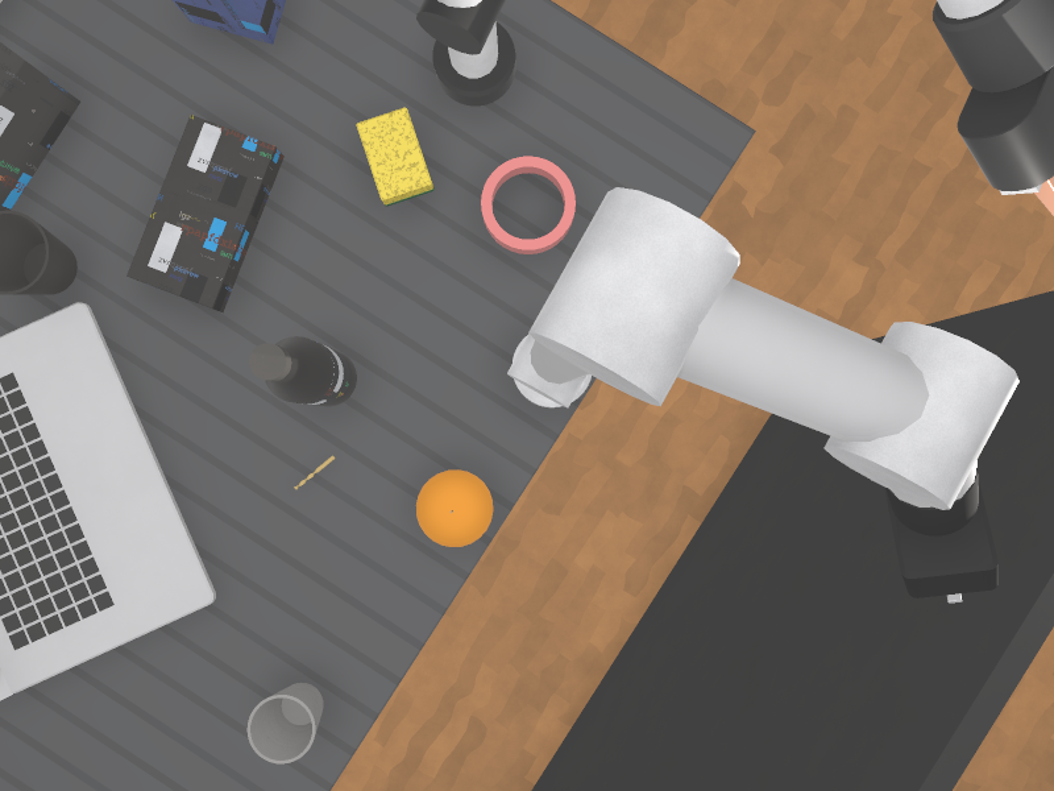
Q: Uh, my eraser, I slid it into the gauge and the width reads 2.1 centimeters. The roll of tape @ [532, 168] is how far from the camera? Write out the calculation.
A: True size ≈ 9.7 cm
Edge pixels: (481, 205), (575, 205)
Size in pixels = 575 − 481 = 94 px
Focal length ≈ 940 px
Distance from the camera = focal length × true size ÷ size in pixels = 940 × 9.7 ÷ 94 = 97.0 cm
